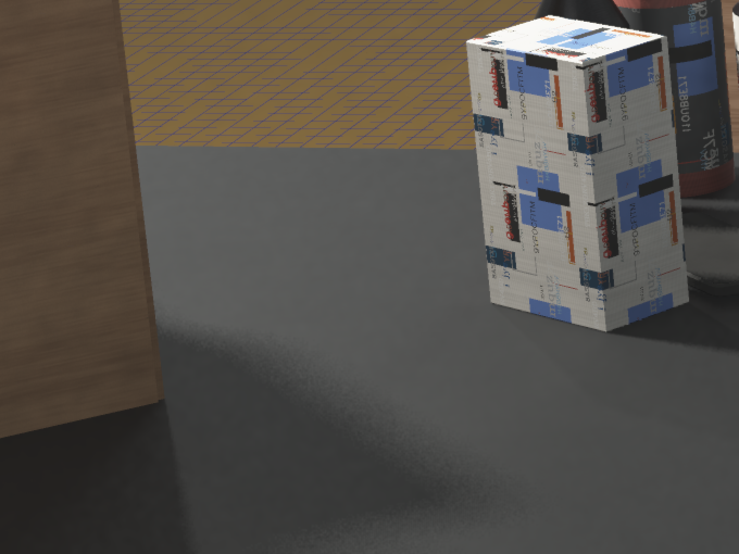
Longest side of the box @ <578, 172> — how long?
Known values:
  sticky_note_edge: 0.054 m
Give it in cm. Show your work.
Distance from the camera ≈ 254.8 cm
Edge pixels: (565, 18), (590, 327)
Size in the image = √((590 − 565)² + (327 − 18)²) = 310 px
Focal length ≈ 4490 px
Physical size = distance from the camera × size in the image ÷ focal length = 254.8 × 310 ÷ 4490 = 17.6 cm
